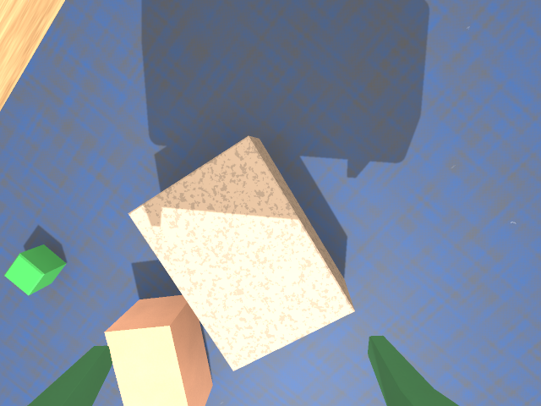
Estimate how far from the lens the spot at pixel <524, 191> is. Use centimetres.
18.6 centimeters

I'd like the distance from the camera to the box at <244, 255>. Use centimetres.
16.5 centimeters

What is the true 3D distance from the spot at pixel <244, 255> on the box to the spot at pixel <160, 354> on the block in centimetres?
8.3 centimeters

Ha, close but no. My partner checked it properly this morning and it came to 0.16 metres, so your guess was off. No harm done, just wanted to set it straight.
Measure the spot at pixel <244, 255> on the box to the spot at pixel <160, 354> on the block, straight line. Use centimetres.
16 centimeters

